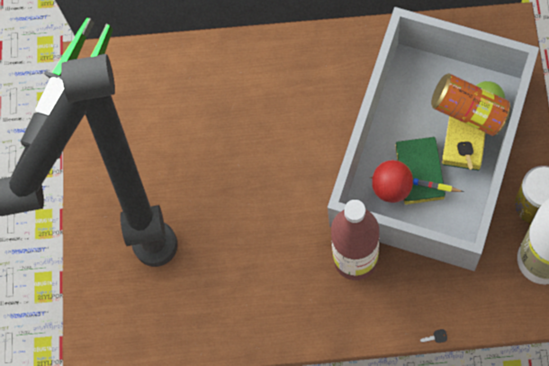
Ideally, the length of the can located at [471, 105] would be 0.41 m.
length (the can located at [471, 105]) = 0.13 m.
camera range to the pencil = 1.99 m.
